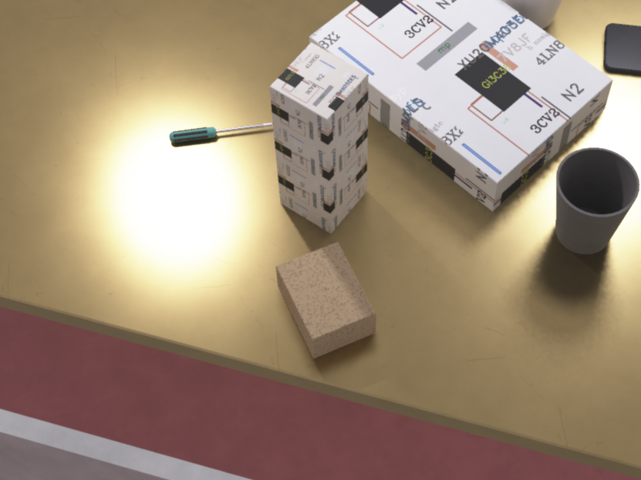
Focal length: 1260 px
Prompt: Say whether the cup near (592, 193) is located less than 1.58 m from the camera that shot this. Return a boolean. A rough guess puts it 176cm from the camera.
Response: true

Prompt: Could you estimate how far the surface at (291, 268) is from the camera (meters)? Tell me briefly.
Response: 1.32 m, roughly.

